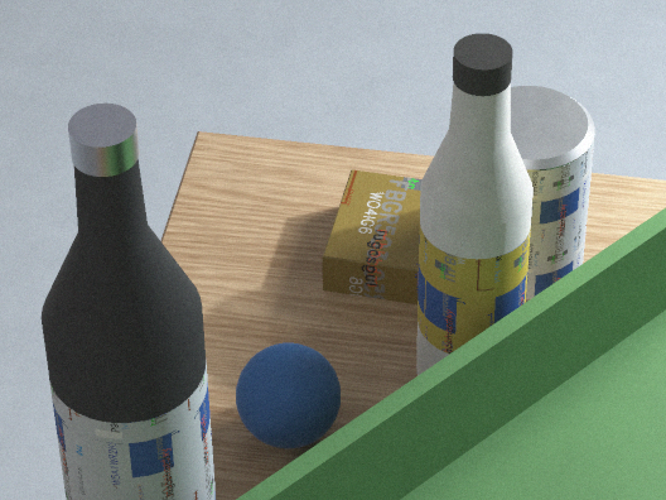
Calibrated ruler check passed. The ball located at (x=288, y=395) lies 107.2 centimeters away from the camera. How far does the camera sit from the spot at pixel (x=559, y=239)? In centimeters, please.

115.4 centimeters

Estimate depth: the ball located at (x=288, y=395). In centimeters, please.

107.2 centimeters

